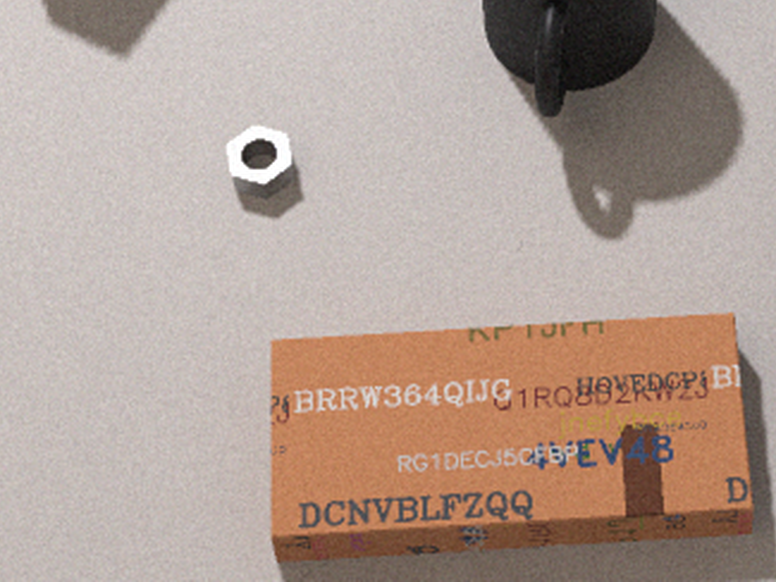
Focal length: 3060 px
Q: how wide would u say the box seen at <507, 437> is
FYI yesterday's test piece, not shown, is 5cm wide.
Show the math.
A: Depth: about 121.9 cm
Edges: (501, 328), (514, 547)
Span in pixels = sqrt((514 - 501)^2 + (547 - 328)^2) = 219 px
True span = depth * span in pixels / focal length = 121.9 * 219 / 3060 = 8.7 cm
